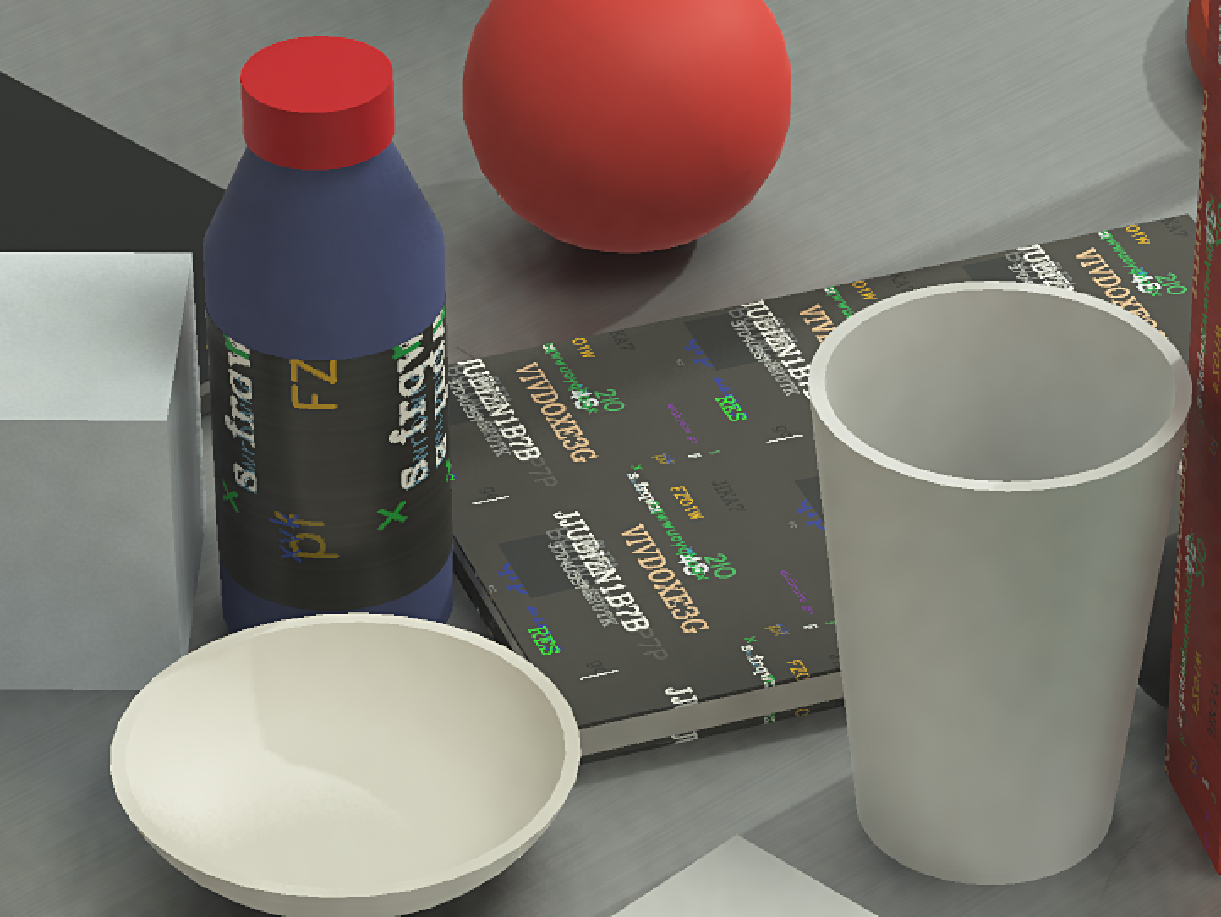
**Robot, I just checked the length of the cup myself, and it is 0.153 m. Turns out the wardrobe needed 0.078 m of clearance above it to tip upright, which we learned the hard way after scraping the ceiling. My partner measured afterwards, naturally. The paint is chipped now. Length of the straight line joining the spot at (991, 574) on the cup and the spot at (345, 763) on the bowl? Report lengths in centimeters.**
Around 20 cm

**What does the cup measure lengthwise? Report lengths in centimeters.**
15.3 cm

